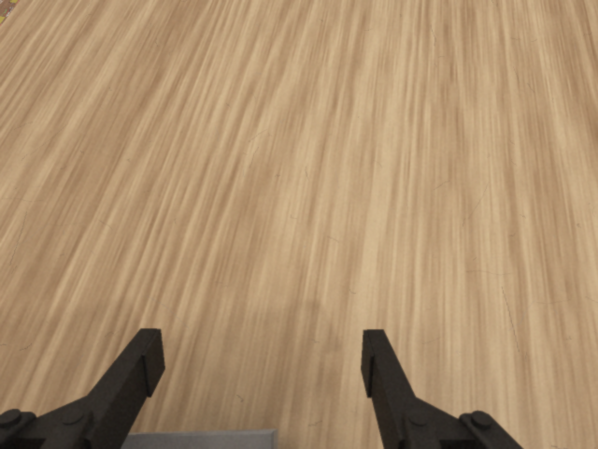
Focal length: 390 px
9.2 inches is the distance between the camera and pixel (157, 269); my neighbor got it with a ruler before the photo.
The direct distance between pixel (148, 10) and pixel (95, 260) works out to 8.9 inches.
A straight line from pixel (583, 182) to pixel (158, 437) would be 11.4 inches long.
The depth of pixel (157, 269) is 9.2 inches.
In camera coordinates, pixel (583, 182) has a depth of 10.3 inches.
